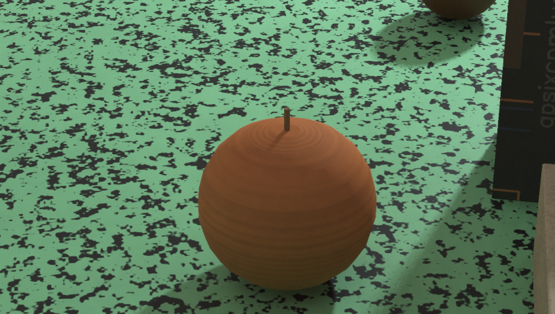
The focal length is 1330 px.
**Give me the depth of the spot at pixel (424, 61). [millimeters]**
787mm

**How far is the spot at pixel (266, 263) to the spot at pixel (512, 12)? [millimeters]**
164mm

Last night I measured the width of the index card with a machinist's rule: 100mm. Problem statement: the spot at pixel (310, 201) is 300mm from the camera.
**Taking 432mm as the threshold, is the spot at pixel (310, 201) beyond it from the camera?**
no

